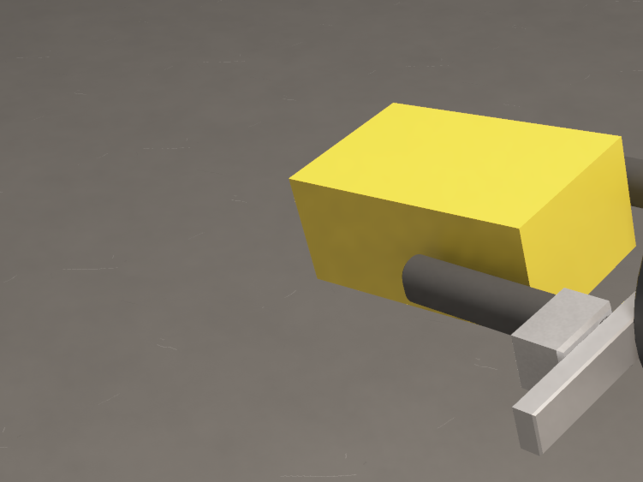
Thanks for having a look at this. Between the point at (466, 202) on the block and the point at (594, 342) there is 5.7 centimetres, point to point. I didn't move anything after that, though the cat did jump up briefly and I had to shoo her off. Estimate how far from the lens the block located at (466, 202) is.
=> That's 31 centimetres.
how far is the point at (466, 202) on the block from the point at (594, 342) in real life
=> It's 5.7 centimetres, as stated.
